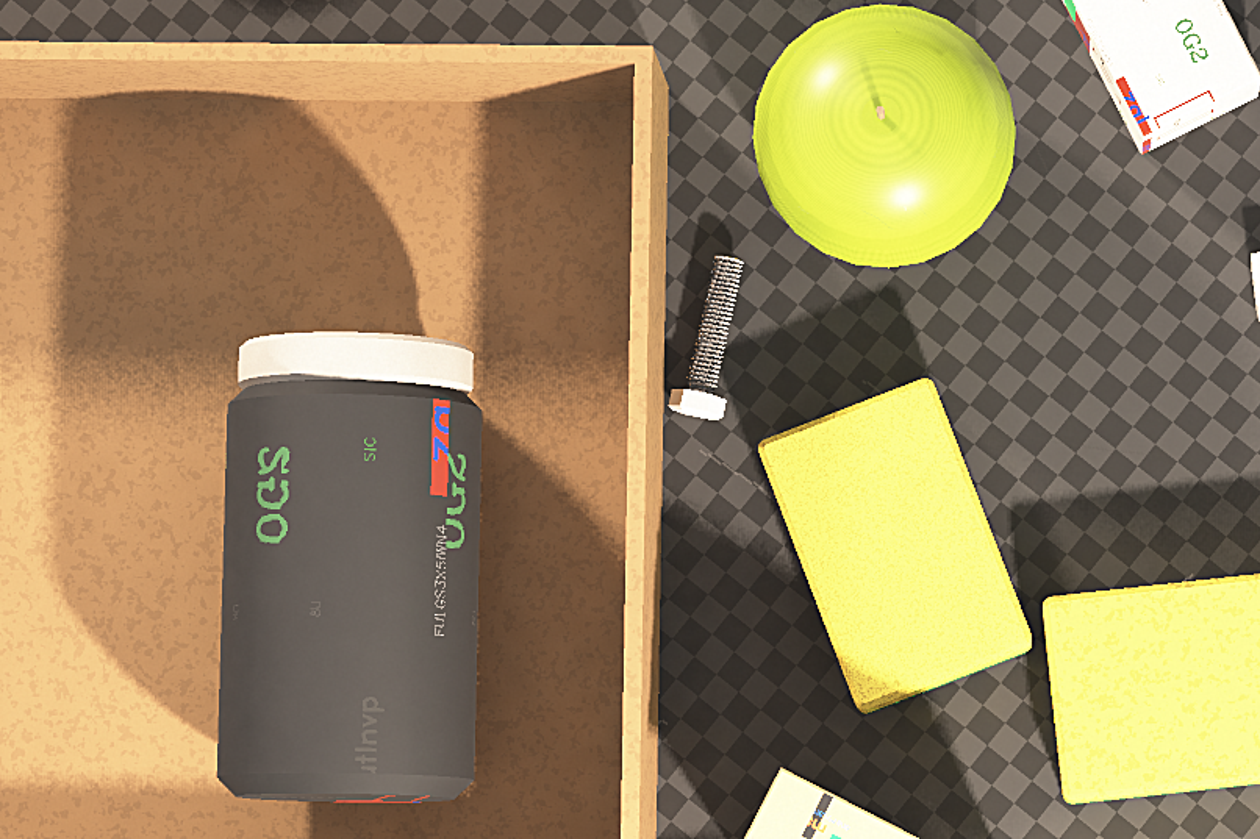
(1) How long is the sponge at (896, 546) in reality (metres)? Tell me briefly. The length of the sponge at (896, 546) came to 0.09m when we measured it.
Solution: Using the given value, 0.09m.
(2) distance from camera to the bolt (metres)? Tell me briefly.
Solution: Depth: 1.64m.
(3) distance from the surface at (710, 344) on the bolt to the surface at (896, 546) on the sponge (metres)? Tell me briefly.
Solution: I get 0.09m.
